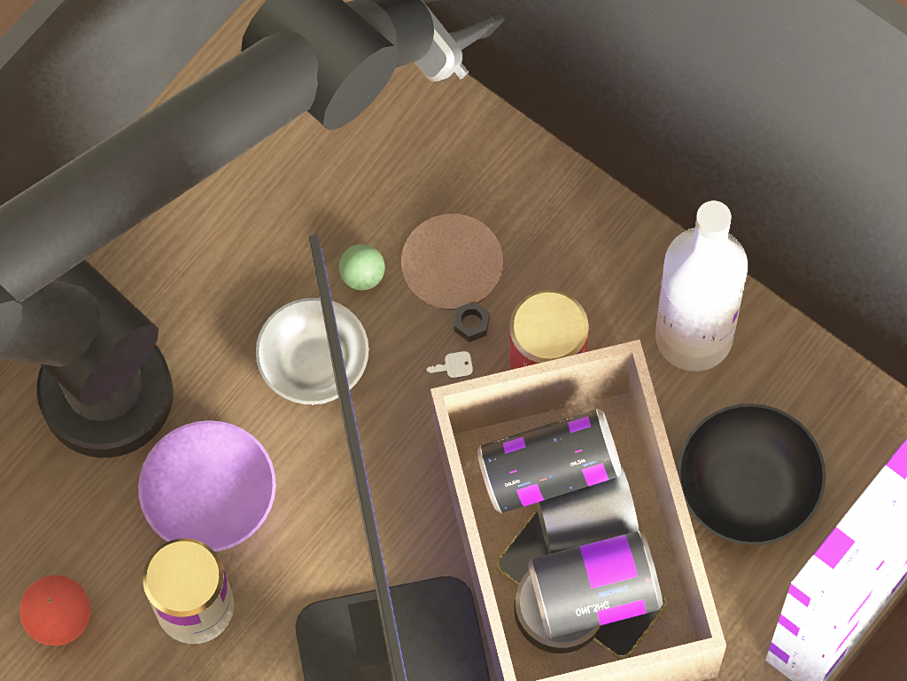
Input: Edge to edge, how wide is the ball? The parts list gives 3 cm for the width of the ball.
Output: 3 cm
